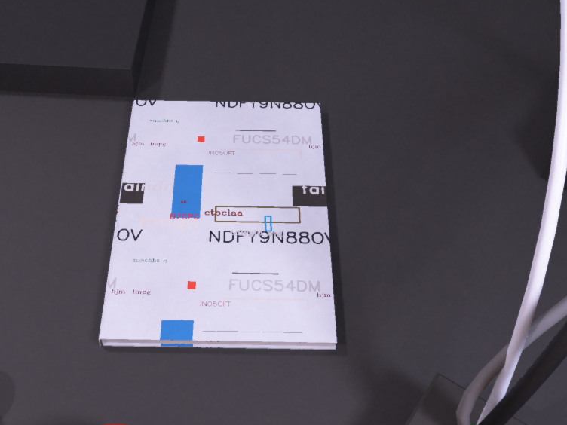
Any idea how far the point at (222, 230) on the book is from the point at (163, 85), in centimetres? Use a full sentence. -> The 3D distance between the point at (222, 230) on the book and the point at (163, 85) comes to 17.1 cm.
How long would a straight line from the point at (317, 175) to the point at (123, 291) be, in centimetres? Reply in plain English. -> Straight-line distance, the point at (317, 175) to the point at (123, 291): 17.2 cm.
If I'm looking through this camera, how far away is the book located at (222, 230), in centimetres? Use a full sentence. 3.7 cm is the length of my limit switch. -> Along the camera's viewing axis, the book located at (222, 230) is 56.2 cm out.
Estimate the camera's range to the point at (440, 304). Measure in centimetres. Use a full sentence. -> The camera sees the point at (440, 304) at a depth of 54.2 cm.
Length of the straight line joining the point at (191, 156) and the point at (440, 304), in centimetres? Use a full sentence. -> The segment joining the point at (191, 156) and the point at (440, 304) has a length of 21.5 cm.
